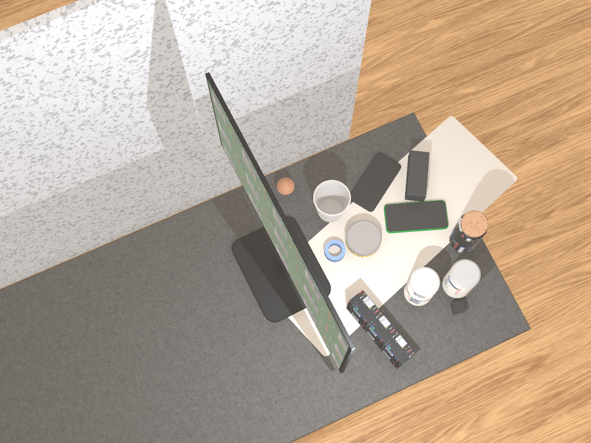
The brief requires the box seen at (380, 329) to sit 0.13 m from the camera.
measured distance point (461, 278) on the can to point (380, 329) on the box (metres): 0.21
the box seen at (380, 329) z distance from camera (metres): 1.85
